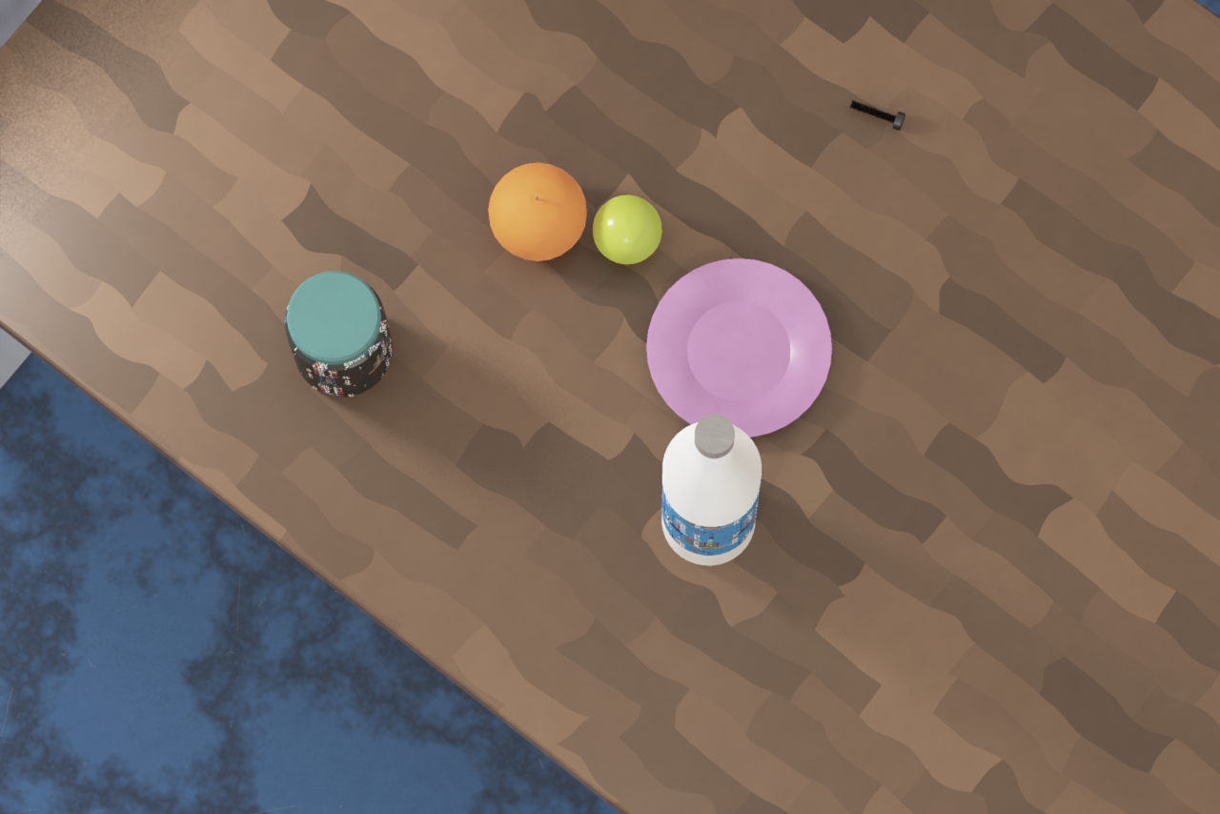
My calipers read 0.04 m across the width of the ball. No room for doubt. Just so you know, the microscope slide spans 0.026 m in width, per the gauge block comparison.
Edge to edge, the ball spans 0.04 m.
